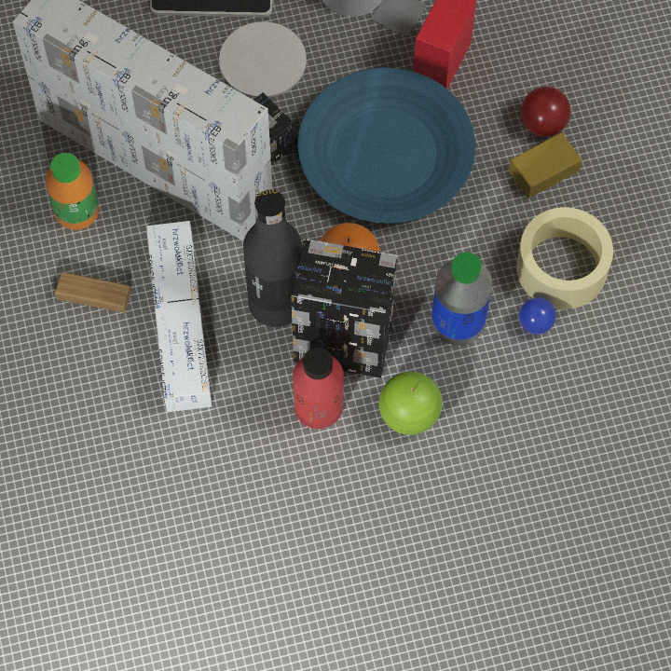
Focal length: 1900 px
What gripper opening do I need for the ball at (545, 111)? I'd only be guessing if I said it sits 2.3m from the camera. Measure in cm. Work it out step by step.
Distance: about 211.0 cm
Opposite edges: (520, 111), (570, 111)
Size in the image = 570 - 520 = 50 px
Actual size = distance * size in the image / focal length = 211.0 * 50 / 1900 = 5.6 cm
